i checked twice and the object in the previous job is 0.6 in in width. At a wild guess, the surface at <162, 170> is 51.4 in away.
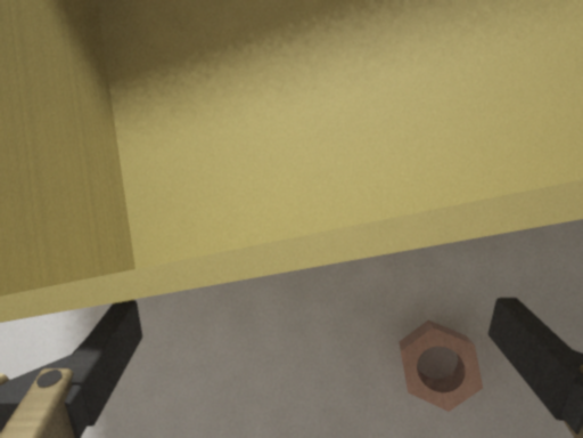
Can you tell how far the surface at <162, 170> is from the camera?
6.9 in.

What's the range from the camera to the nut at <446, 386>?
5.3 in.

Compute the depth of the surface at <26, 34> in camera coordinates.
5.6 in.

